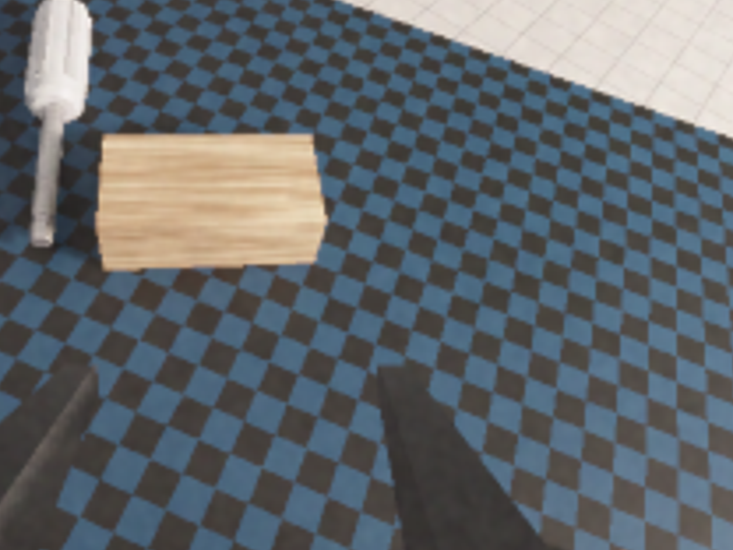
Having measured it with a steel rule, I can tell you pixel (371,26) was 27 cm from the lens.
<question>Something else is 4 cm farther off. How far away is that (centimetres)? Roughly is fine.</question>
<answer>31 cm</answer>
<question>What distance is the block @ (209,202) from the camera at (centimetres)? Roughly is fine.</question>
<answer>Approximately 18 cm</answer>
